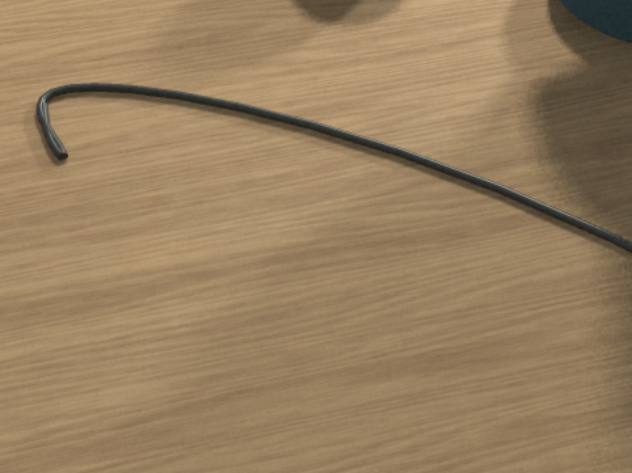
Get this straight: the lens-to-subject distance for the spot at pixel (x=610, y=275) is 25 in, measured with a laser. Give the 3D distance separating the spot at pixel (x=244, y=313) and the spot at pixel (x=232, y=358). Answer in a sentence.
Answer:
Between the spot at pixel (x=244, y=313) and the spot at pixel (x=232, y=358), the distance is 0.9 in.
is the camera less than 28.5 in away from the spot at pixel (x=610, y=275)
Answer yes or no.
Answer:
yes
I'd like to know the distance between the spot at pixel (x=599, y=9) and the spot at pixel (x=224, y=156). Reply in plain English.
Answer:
Straight-line distance, the spot at pixel (x=599, y=9) to the spot at pixel (x=224, y=156): 7.4 in.
